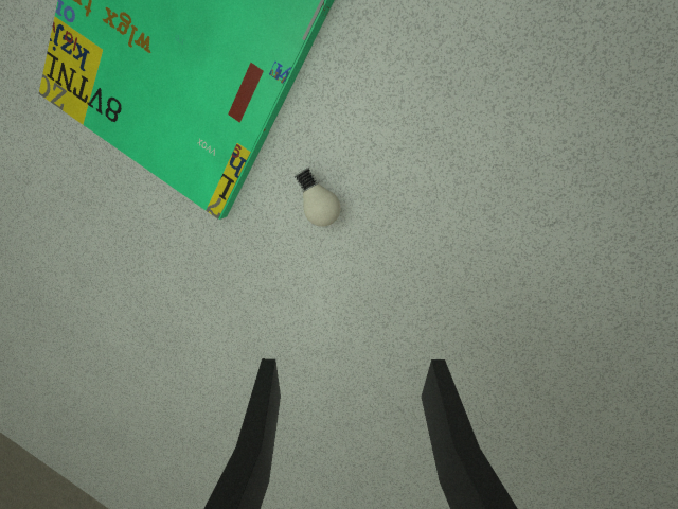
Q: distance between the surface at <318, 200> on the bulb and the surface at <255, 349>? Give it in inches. They're about 5.8 inches apart.
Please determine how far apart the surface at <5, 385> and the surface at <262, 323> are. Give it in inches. ~13.4 inches
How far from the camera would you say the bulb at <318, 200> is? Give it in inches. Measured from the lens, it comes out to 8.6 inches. Depth: 8.6 inches.
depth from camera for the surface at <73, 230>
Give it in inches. 11.8 inches.
